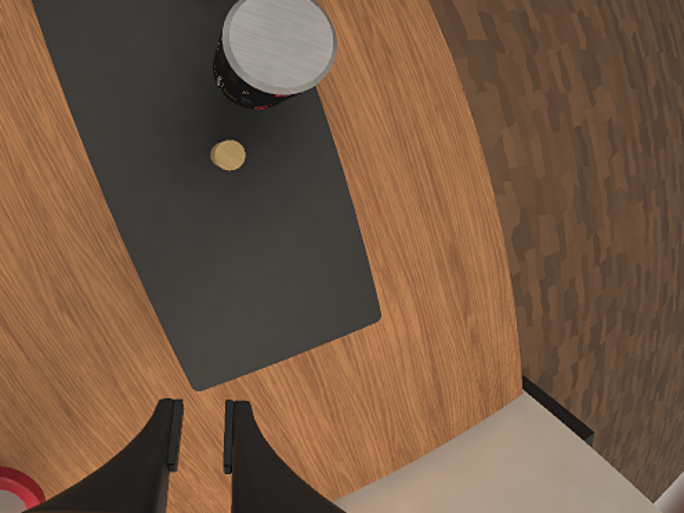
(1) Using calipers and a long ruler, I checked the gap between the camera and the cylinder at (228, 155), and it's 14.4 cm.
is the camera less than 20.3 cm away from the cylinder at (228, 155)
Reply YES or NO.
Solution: YES.
